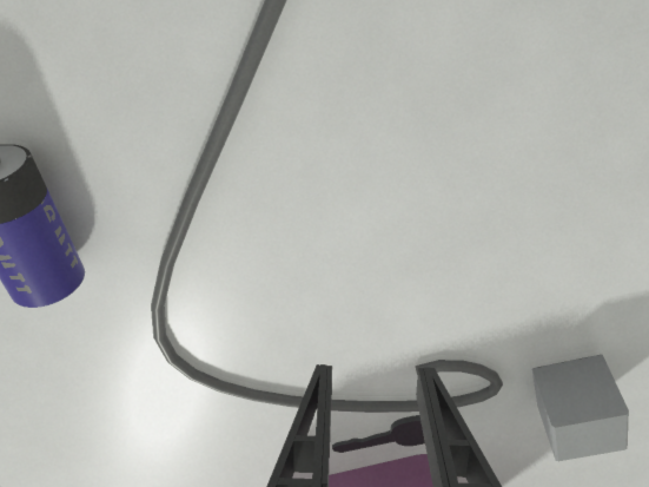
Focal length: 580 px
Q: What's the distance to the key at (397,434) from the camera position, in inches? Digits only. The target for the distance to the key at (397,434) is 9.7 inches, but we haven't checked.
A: 11.7
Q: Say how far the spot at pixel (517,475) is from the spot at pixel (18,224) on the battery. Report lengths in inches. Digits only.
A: 11.6
